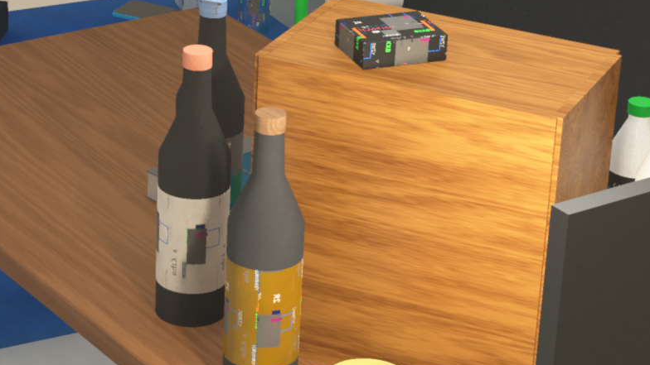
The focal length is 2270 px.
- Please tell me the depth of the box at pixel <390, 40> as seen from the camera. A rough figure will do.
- 2.2 m
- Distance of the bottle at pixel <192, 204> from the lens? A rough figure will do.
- 2.3 m
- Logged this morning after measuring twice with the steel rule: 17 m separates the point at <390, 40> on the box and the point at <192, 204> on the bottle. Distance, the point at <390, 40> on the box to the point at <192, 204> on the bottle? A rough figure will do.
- I think there's been a mix-up: it looks like 0.3 m, not 17 m.
